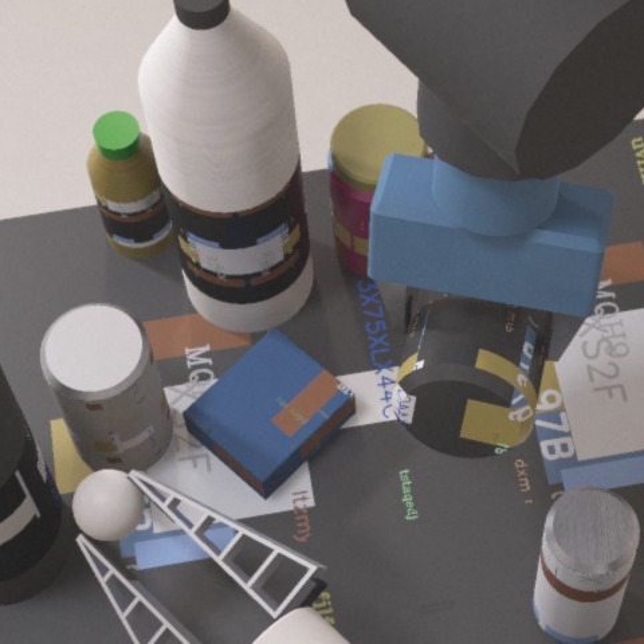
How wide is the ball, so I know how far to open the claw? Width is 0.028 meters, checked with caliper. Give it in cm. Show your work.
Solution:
Actual size ≈ 2.8 cm, as given
So the width is 2.8 cm.
